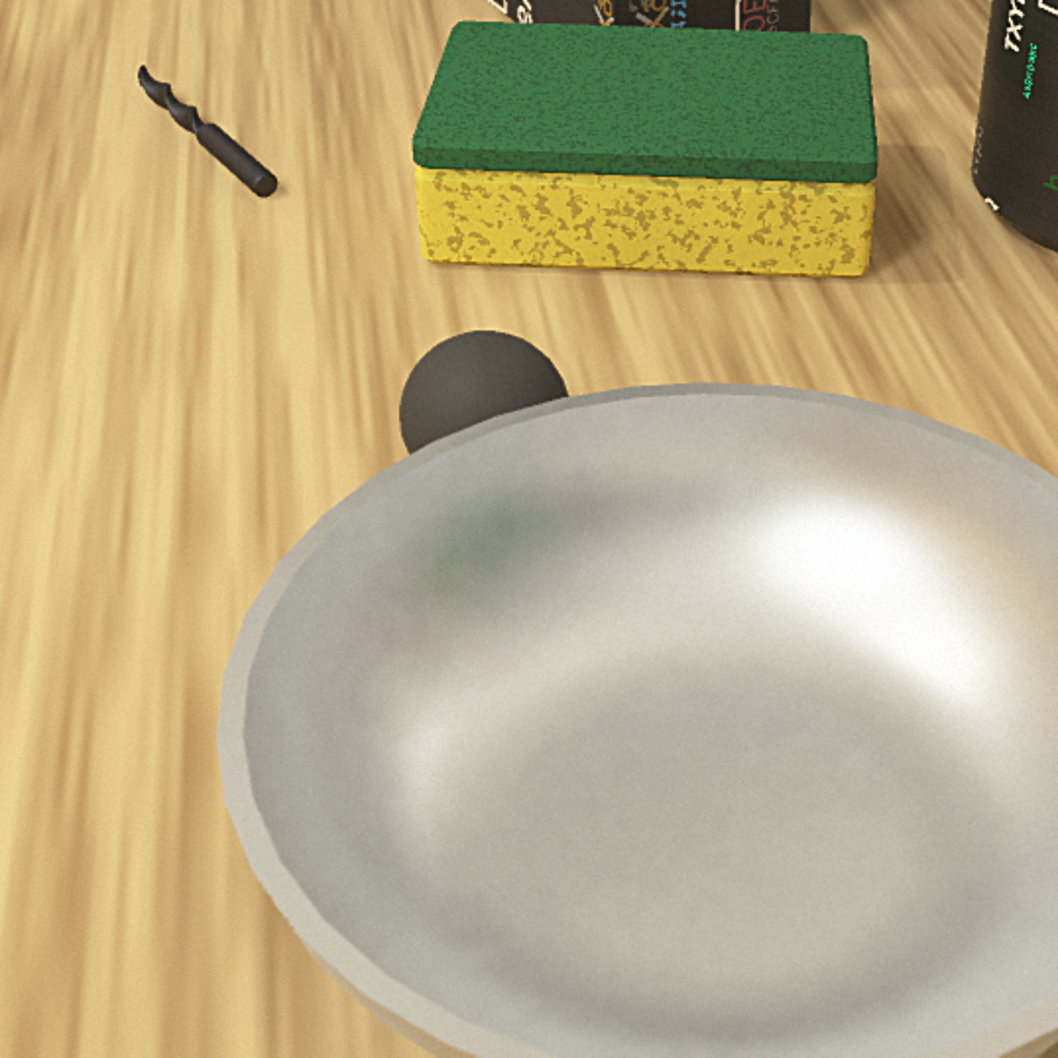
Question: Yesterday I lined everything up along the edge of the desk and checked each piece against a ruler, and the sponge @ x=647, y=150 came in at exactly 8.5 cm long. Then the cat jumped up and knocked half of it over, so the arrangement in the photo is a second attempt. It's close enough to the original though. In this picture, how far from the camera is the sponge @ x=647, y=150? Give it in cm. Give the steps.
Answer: True size: about 8.5 cm (as stated)
Edges: (411, 140), (877, 157)
Apparent size = sqrt((877 - 411)^2 + (157 - 140)^2) = 466 px
Focal length: about 1770 px
Distance from the camera = focal length * true size / apparent size = 1770 * 8.5 / 466 = 32.3 cm
